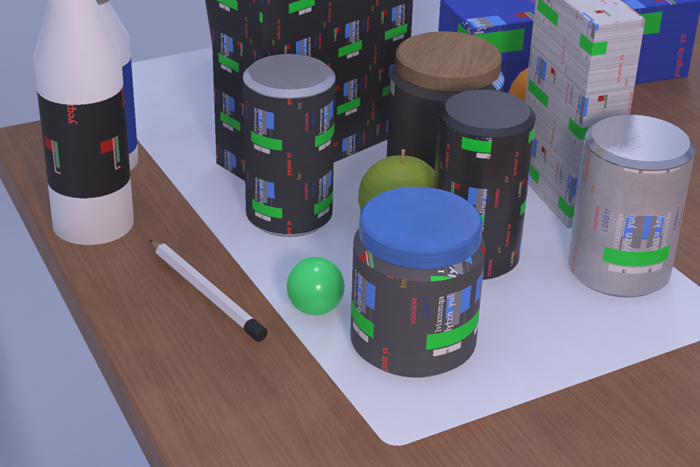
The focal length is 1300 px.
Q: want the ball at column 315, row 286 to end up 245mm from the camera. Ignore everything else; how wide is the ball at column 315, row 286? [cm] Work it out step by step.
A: Depth ≈ 86.8 cm
Edges: (286, 286), (344, 286)
Apparent size = 344 - 286 = 58 px
Physical size = depth * apparent size / focal length = 86.8 * 58 / 1300 = 3.9 cm
